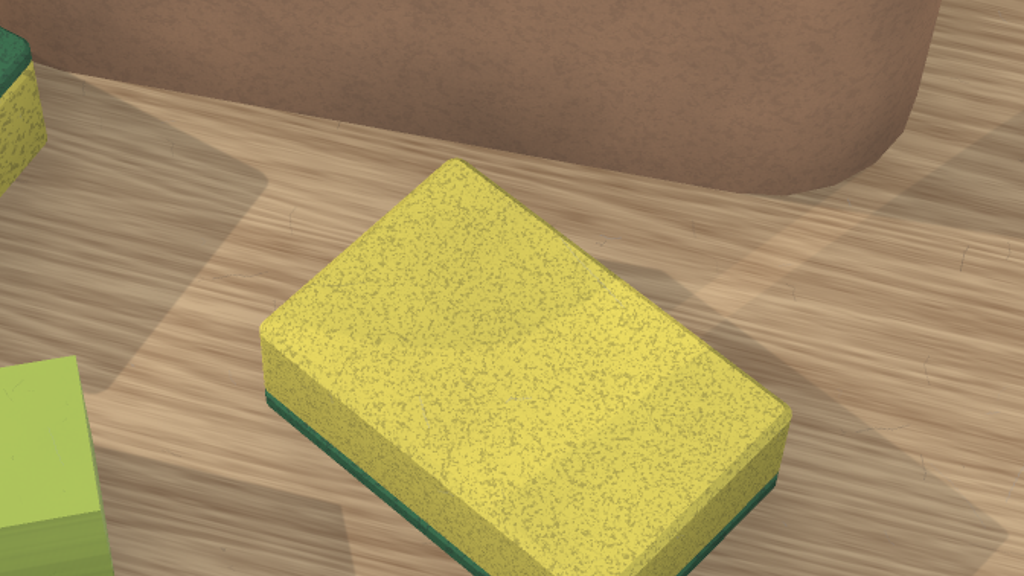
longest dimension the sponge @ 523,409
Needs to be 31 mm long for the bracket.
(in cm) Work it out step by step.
Distance from the camera: about 63.4 cm
Opposite edges: (343, 252), (707, 553)
Span in pixels = sqrt((707 - 343)^2 + (553 - 252)^2) = 472 px
Focal length: about 2740 px
Actual span = distance from the camera * span in pixels / focal length = 63.4 * 472 / 2740 = 10.9 cm
